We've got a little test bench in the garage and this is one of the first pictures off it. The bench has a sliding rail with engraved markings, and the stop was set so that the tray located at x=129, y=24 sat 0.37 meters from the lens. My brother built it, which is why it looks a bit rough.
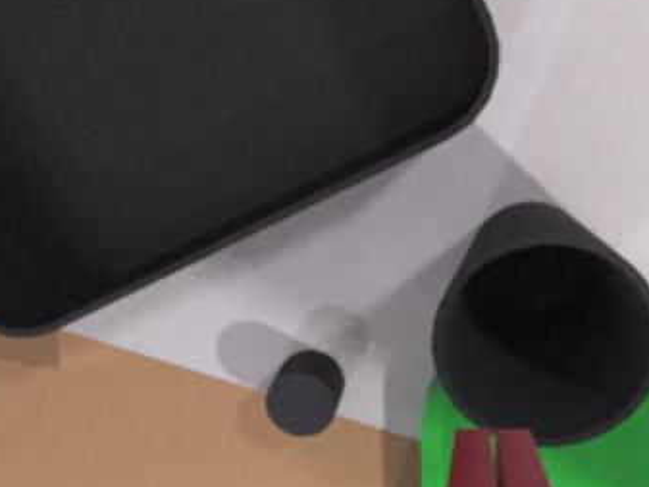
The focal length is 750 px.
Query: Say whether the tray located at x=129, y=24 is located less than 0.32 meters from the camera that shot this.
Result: no
